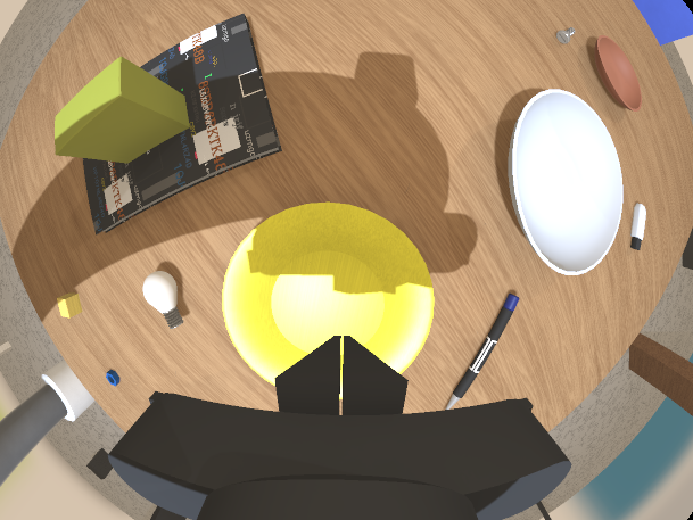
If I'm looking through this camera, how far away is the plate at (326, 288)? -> 18.4 cm.
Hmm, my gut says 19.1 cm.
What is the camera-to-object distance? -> 18.4 cm.
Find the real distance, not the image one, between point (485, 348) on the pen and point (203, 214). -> 24.5 cm.
